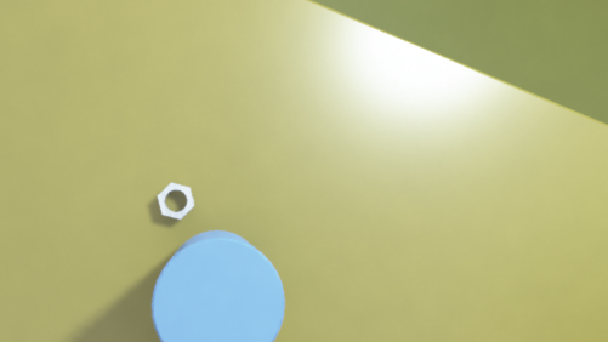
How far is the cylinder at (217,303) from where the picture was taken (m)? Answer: 0.208 meters
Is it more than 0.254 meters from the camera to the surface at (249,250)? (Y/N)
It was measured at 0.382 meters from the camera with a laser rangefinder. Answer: Y
